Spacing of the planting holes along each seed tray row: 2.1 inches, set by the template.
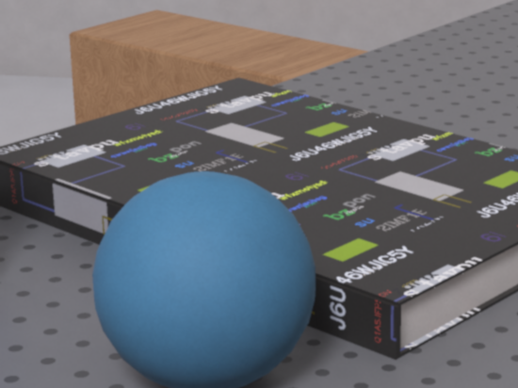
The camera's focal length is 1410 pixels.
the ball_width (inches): 2.2
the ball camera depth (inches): 13.2
